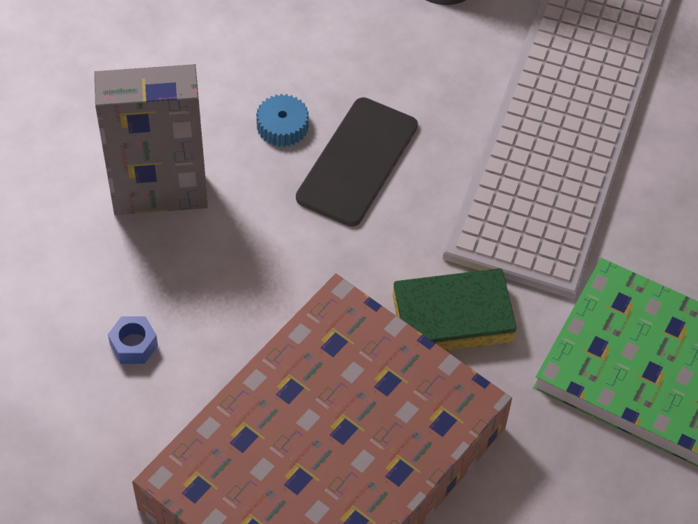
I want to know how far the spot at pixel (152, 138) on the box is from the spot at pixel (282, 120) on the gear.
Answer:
0.18 m
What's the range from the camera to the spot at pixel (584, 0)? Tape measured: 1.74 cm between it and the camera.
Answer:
That 1.74 cm doesn't fit this picture. I'd estimate 1.74 m.
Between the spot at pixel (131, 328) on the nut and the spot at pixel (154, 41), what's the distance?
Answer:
0.35 m
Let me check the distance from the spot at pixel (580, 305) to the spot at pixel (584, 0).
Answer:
0.38 m
